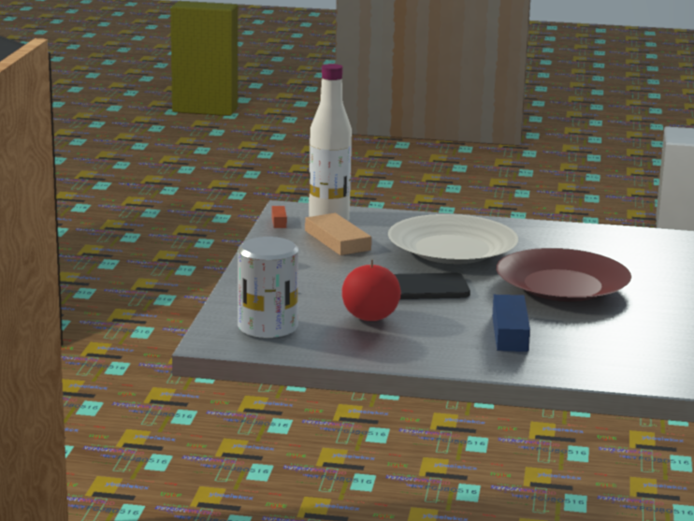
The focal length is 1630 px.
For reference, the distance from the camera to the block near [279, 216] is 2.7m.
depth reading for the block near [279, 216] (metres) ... 2.7
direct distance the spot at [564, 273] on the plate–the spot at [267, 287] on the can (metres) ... 0.53
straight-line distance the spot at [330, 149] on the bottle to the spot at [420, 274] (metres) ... 0.31
